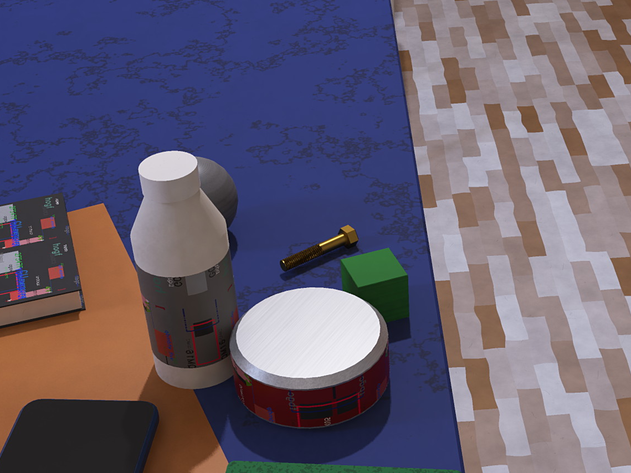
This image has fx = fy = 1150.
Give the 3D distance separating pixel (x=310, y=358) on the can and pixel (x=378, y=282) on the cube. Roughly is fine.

3 inches

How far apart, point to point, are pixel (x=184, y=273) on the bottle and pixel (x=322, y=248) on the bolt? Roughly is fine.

6 inches

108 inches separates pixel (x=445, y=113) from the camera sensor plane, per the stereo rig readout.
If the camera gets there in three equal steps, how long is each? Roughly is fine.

36 inches

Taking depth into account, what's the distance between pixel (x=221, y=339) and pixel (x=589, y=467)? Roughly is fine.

48 inches

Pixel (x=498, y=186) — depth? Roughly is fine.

97 inches

